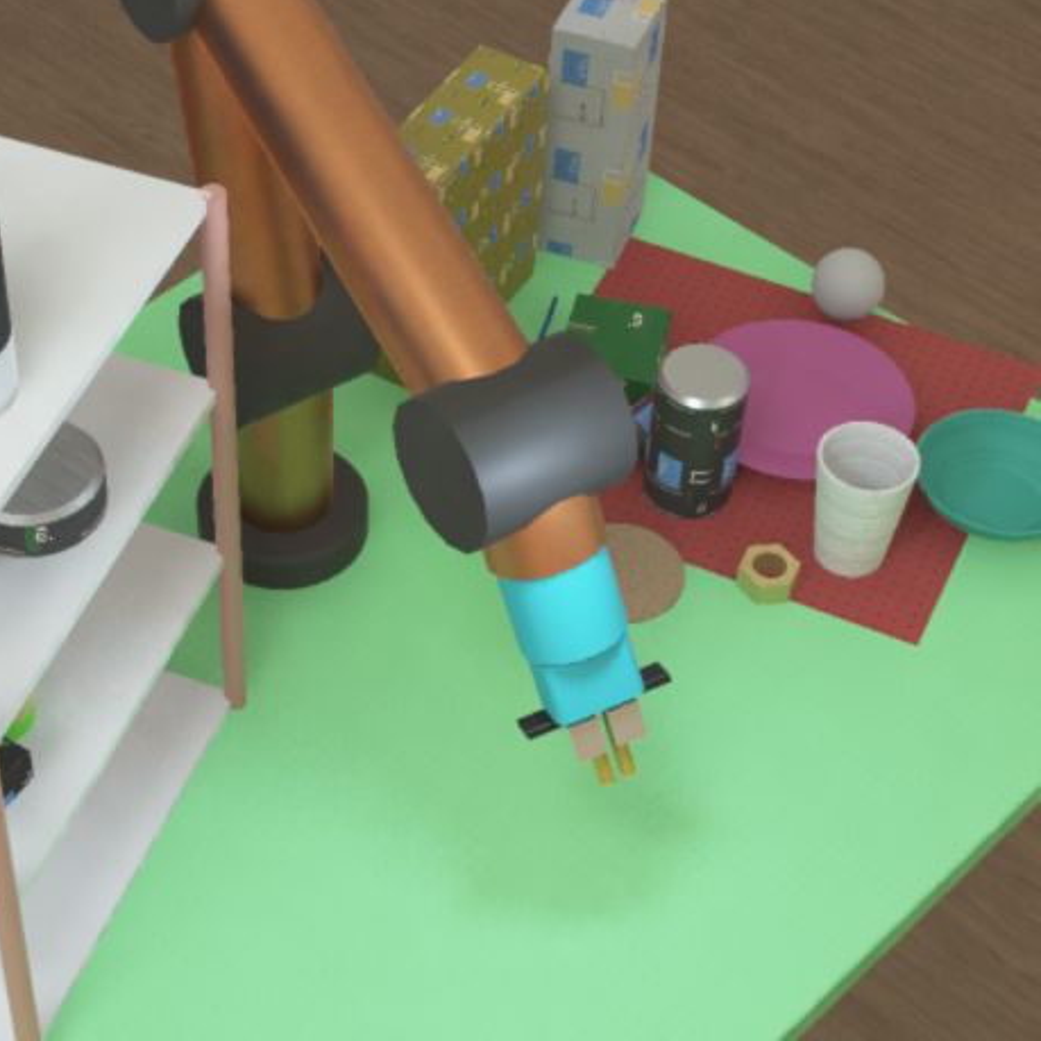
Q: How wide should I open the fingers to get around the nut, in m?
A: 0.04
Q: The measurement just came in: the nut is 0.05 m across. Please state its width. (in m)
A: 0.05
